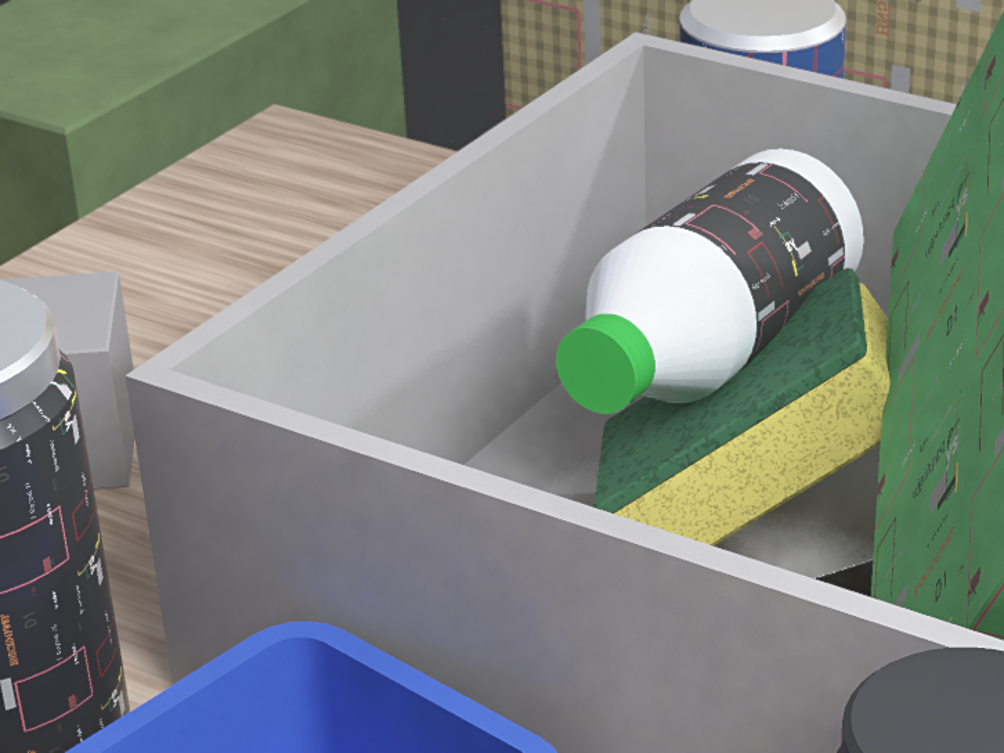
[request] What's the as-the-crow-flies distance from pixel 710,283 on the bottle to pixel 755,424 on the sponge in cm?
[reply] 4.9 centimeters.
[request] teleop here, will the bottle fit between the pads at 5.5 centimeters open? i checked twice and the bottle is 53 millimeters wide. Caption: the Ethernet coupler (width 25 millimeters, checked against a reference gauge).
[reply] Yes.
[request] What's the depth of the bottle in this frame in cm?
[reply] 73.5 centimeters.
